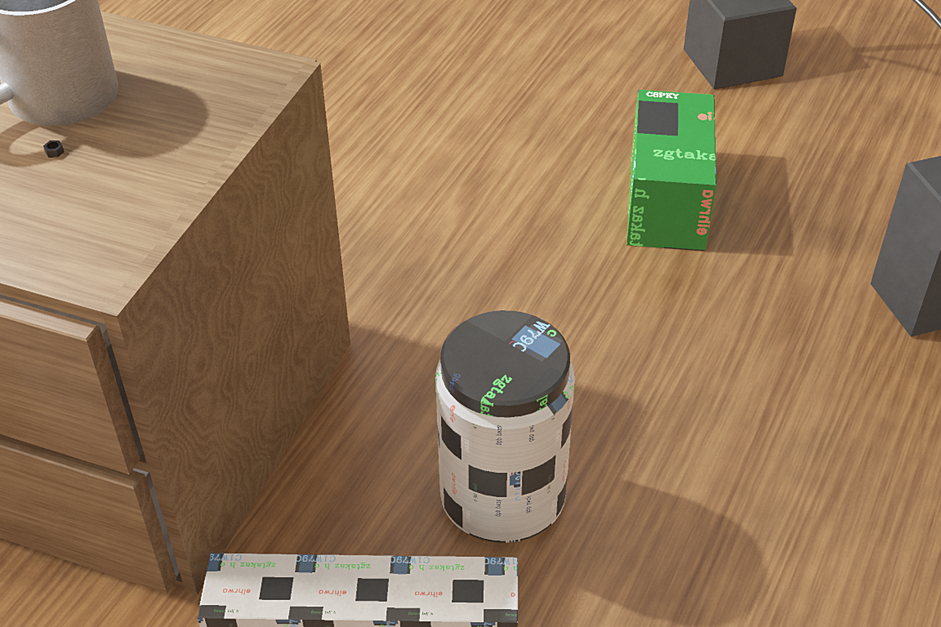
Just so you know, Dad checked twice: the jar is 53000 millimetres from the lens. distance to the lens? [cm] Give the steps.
53000 millimetres can't be right, so I'll go by the picture.
Real span ≈ 8.4 cm
Edge pixels: (437, 426), (570, 426)
Apparent span = 570 - 437 = 133 px
Focal length ≈ 1290 px
Depth = focal length × real span / apparent span = 1290 × 8.4 / 133 = 81.5 cm
